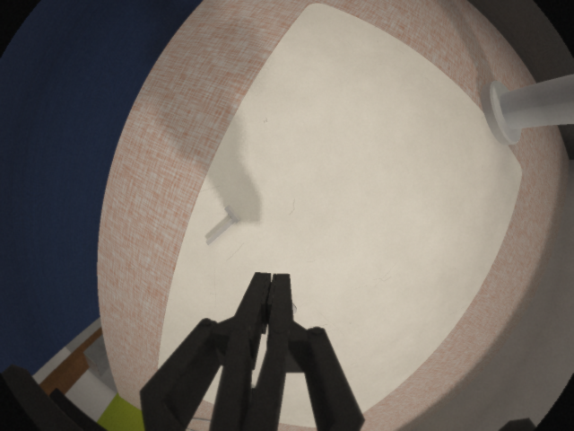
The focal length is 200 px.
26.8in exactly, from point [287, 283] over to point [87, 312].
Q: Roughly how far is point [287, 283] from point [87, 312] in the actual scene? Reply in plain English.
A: Straight line: 26.8in.
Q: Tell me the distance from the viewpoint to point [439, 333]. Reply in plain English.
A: The camera is 6.4in from point [439, 333].
